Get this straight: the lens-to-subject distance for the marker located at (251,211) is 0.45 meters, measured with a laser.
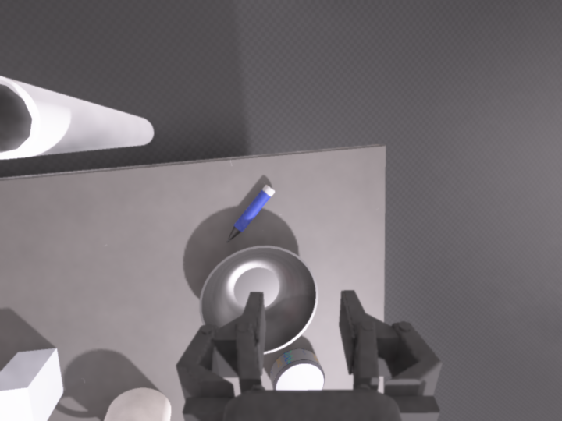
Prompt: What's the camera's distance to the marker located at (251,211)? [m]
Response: 0.45 meters

